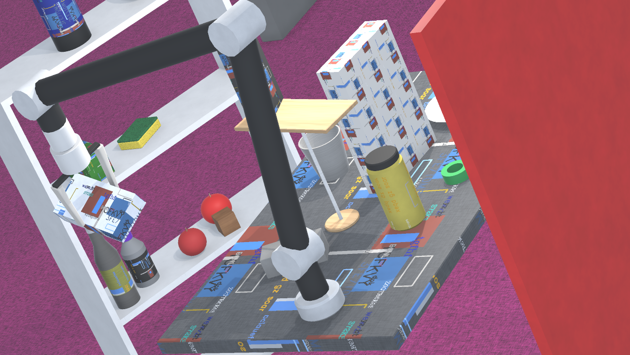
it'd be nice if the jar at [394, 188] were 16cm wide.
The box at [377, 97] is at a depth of 407cm.
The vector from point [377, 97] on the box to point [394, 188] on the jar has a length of 23cm.
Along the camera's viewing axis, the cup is 420cm out.
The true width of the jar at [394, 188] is 7cm.
